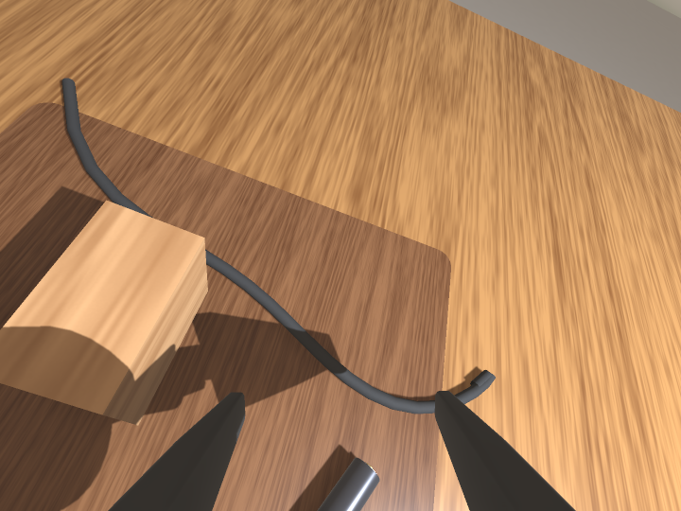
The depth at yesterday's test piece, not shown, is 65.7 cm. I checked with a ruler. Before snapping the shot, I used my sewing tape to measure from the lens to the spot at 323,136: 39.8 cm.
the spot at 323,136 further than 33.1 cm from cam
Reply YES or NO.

YES.

